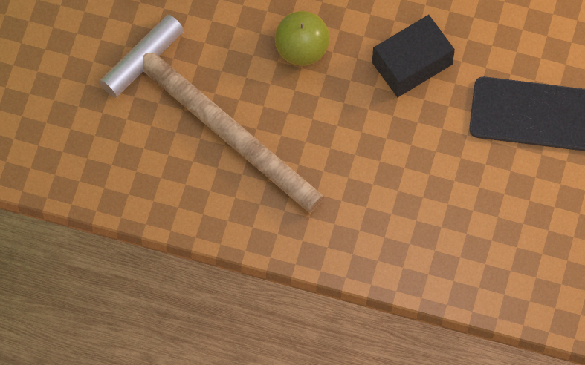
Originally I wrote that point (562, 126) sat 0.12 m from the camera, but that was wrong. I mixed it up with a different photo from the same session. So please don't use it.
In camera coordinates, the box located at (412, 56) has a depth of 2.77 m.
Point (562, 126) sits 2.78 m from the camera.
